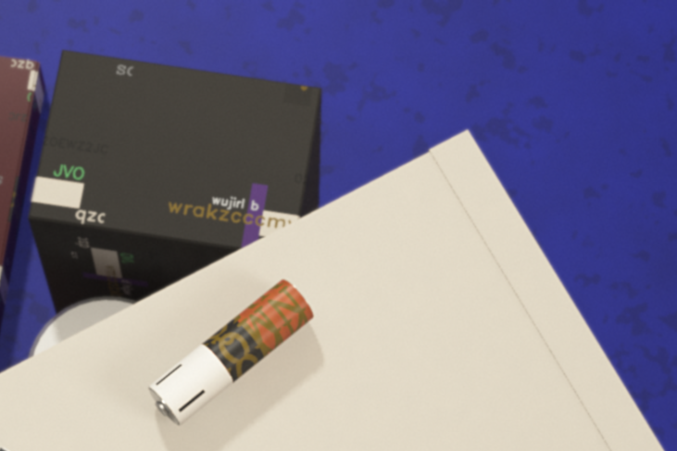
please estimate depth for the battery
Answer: Estimated at 28.2 inches.
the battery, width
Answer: About 0.5 inches across.
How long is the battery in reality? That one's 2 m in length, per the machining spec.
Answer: I think there's been a mix-up: it looks like 2 inches, not 2 m.
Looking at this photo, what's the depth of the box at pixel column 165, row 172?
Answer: Approximately 35.2 inches.
